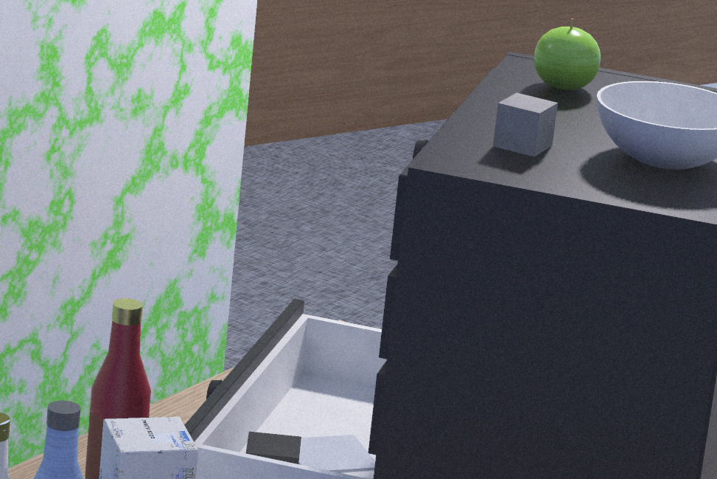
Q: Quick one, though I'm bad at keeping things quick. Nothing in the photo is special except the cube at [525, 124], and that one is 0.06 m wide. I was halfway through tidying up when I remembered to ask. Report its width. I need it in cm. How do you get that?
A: Physical size ~ 6.0 cm (from the question)
There's nothing to calculate: the width is 6.0 cm.
